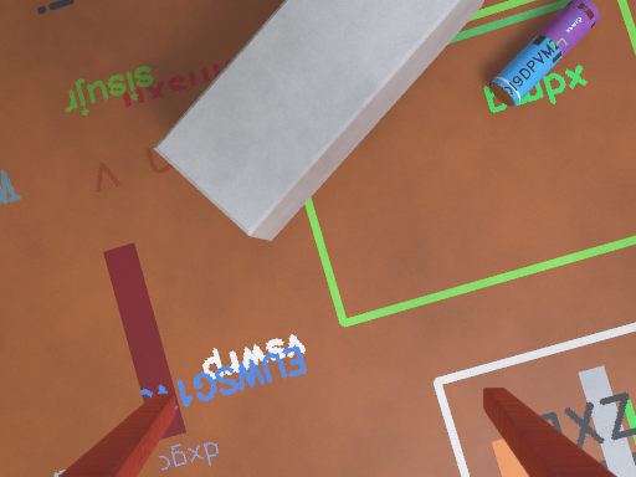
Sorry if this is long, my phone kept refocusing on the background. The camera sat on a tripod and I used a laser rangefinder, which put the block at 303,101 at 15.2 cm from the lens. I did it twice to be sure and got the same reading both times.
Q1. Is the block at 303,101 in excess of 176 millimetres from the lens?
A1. No.

